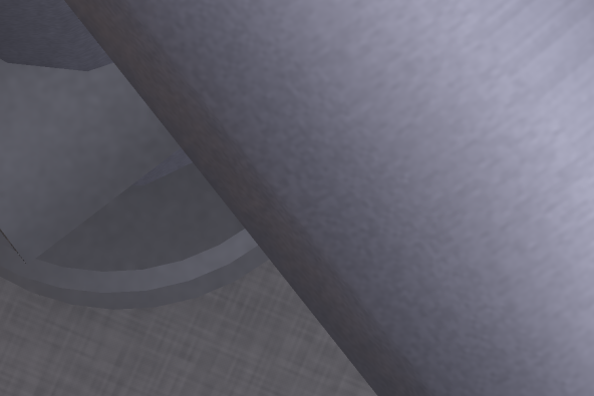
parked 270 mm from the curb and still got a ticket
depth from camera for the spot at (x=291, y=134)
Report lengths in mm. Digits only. 298
